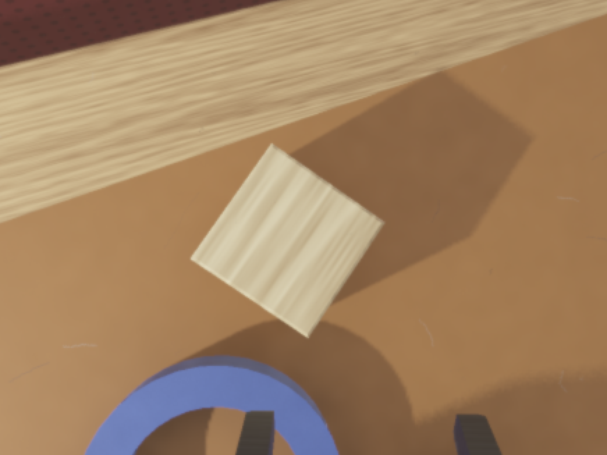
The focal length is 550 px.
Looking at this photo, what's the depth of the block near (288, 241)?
About 206 millimeters.
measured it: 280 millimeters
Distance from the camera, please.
Depth: 280 millimeters.
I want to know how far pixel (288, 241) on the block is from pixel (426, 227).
I get 119 millimeters.
